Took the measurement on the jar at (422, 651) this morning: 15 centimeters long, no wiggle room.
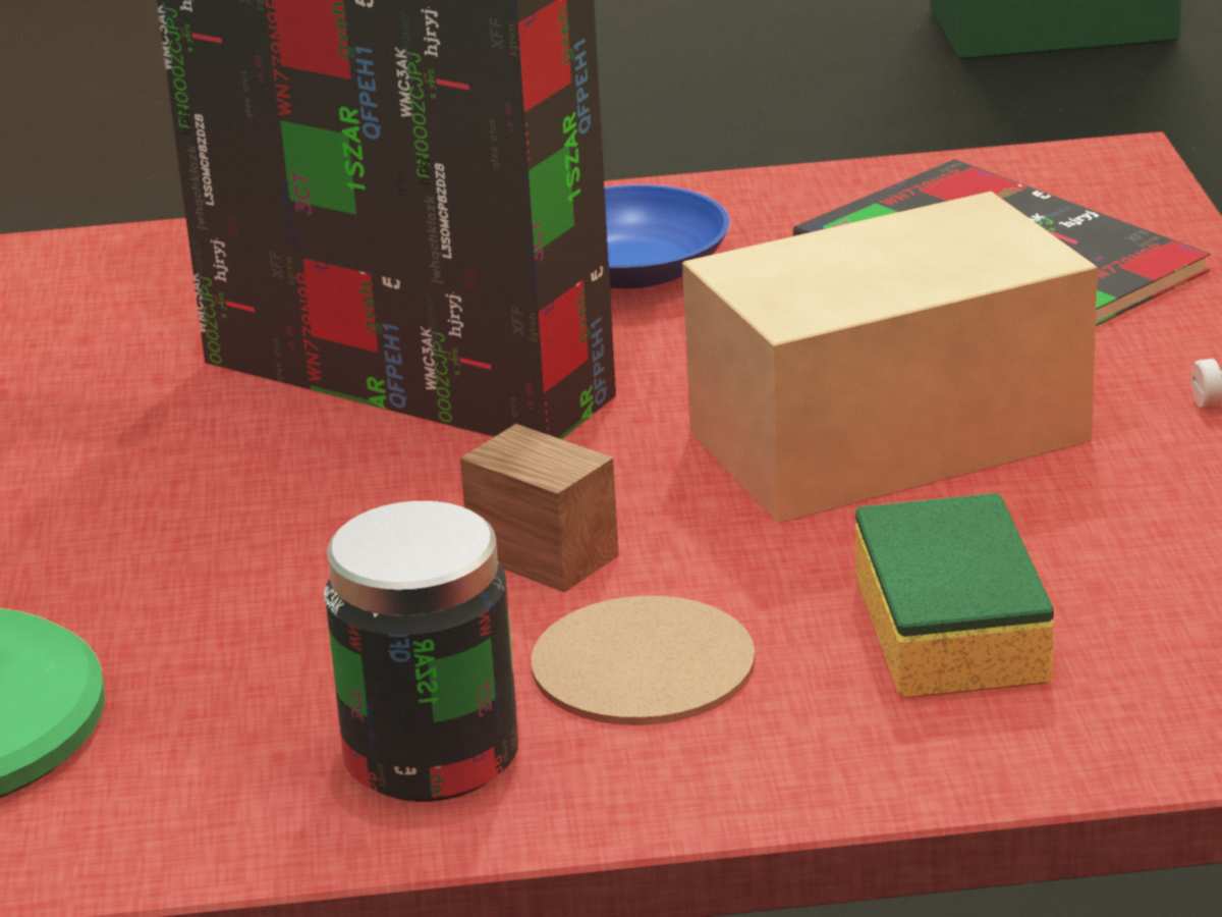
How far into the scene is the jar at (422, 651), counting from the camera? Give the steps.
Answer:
Physical size ≈ 15.0 cm, as given
Endpoints: (406, 503), (439, 799)
Size in pixels = √((439 - 406)² + (799 - 503)²) = 298 px
Focal length ≈ 2960 px
Distance = focal length × physical size / size in pixels = 2960 × 15.0 / 298 = 149.0 cm
